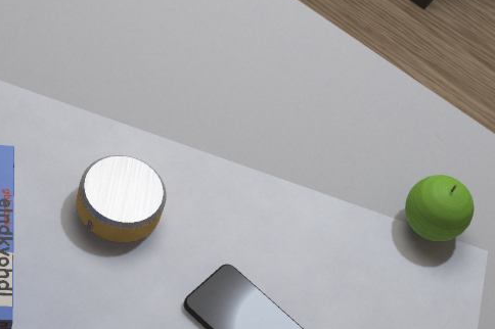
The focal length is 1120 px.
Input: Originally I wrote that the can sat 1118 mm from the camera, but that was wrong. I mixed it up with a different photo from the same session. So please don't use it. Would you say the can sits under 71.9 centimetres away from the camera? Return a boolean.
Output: false
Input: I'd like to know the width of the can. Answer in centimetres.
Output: 8.4 centimetres
